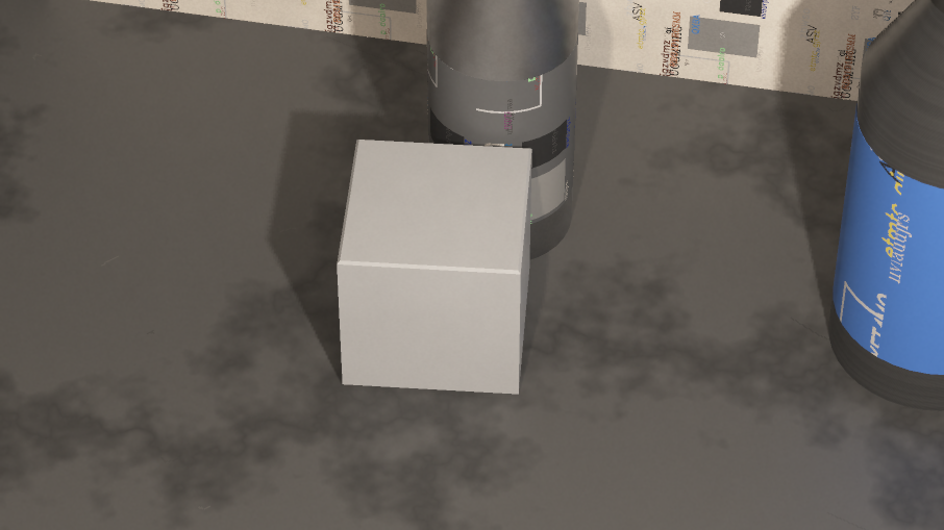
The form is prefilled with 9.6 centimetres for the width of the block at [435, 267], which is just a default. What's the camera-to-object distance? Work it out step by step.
Physical size ~ 5.1 cm
Opposite edges: (338, 261), (528, 271)
Apparent size = sqrt((528 - 338)**2 + (271 - 261)**2) = 190 px
Focal length ~ 2760 px
Distance = focal length * physical size / apparent size = 2760 * 5.1 / 190 = 74.1 cm
